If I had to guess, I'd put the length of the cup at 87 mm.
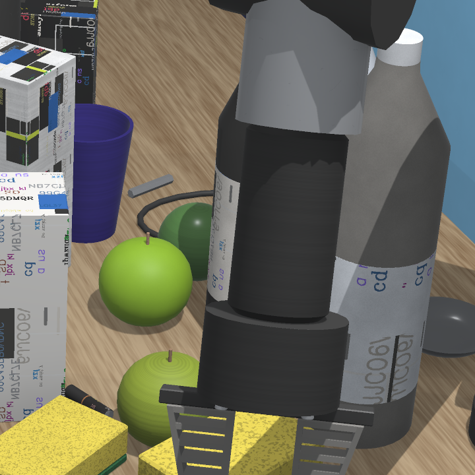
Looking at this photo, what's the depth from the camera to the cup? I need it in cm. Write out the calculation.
Real size ≈ 11.9 cm
Edges: (100, 241), (104, 105)
Size in pixels = √((104 − 100)² + (241 − 105)²) = 136 px
Focal length ≈ 1660 px
Distance from the camera = focal length × real size / size in pixels = 1660 × 11.9 / 136 = 145.2 cm
